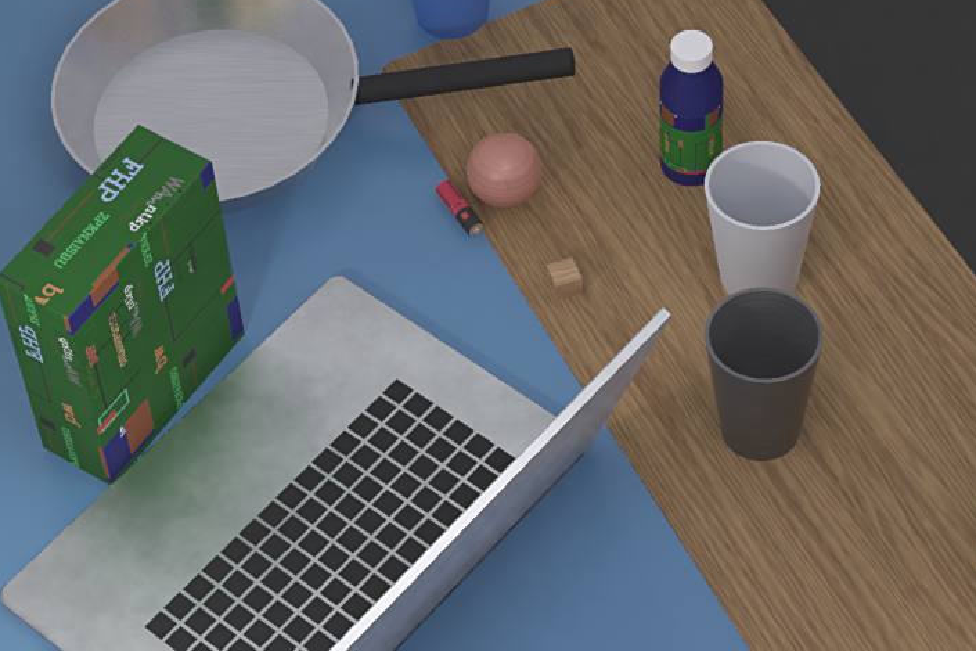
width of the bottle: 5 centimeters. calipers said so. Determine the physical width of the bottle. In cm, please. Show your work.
Real span = 5.0 cm, as given
Answer: 5.0 cm
